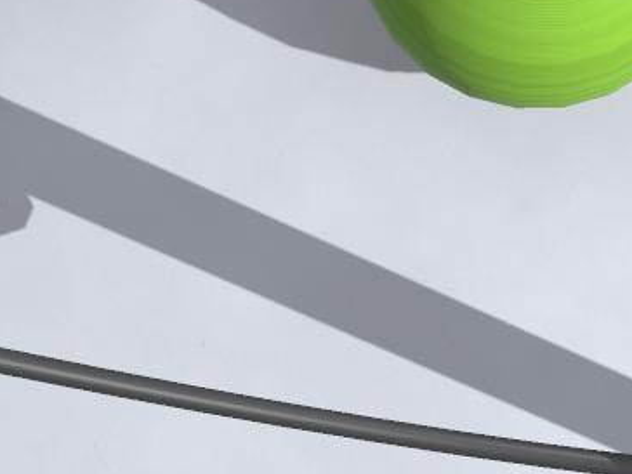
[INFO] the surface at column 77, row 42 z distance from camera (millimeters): 653
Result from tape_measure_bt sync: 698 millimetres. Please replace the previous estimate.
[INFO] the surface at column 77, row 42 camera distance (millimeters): 698
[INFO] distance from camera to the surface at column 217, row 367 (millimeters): 682
